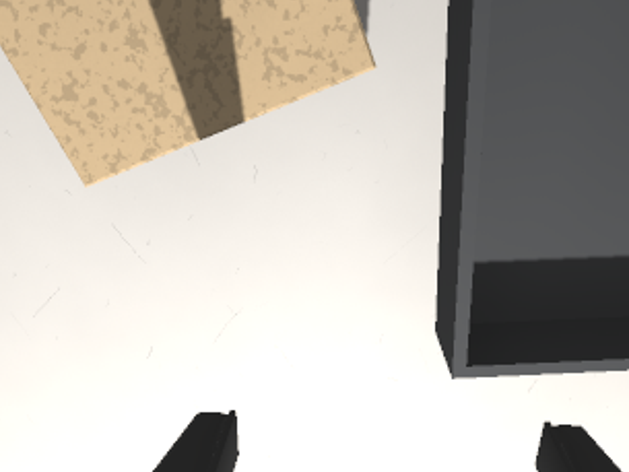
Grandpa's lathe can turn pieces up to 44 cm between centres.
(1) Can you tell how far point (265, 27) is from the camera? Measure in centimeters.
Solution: 14.4 cm from the camera.
